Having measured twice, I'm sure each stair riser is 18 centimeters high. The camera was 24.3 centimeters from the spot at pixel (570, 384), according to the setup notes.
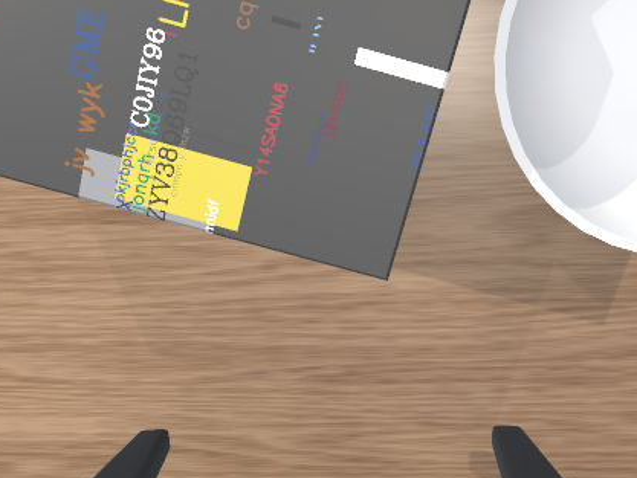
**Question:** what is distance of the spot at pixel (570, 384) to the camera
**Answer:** I'll go with the given 24.3 centimeters.

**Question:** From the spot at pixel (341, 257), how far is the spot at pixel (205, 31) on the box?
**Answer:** 6.2 centimeters

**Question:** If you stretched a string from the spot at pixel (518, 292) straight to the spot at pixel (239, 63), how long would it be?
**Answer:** It comes to 13 centimeters.

